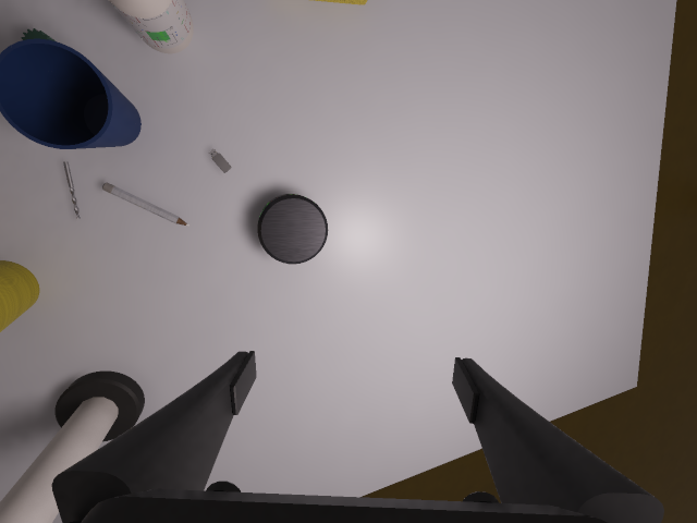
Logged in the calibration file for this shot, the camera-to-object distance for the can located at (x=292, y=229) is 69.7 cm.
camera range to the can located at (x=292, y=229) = 69.7 cm.
